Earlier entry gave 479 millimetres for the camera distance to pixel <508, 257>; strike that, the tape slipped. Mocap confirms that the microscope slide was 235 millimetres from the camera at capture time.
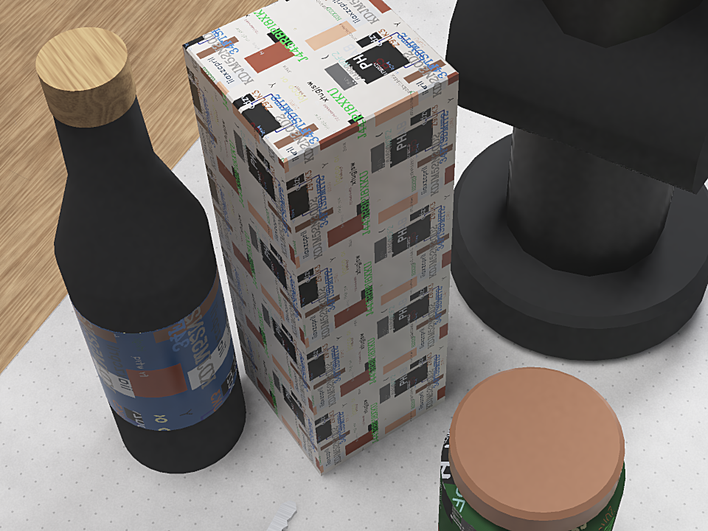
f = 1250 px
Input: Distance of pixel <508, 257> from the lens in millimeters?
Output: About 601 millimetres.
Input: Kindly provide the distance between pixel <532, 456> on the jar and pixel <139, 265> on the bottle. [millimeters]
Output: About 157 millimetres.
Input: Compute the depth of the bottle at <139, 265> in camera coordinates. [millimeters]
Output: About 459 millimetres.
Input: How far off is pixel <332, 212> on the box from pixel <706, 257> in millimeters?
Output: About 238 millimetres.
